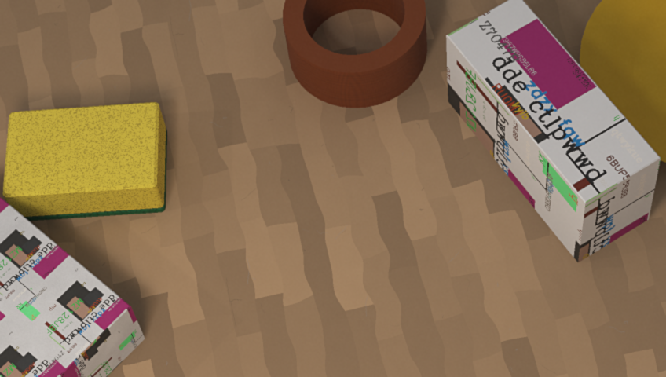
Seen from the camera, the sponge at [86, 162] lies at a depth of 1157 mm.
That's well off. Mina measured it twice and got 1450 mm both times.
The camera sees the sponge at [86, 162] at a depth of 1450 mm.
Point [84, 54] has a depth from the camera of 1571 mm.
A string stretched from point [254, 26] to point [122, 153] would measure 209 mm.
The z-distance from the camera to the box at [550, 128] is 1360 mm.
